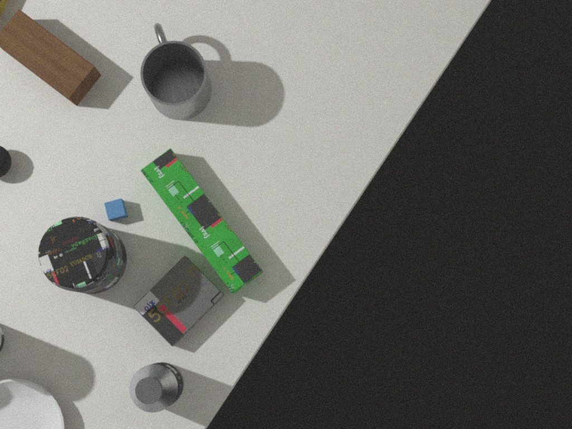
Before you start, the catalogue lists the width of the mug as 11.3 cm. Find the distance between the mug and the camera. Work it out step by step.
Actual size = 11.3 cm (given)
Edge pixels: (145, 58), (208, 101)
Size in the image = √((208 − 145)² + (101 − 58)²) = 76 px
Focal length ≈ 1020 px
Depth = focal length × actual size ÷ size in the image = 1020 × 11.3 ÷ 76 = 151.7 cm
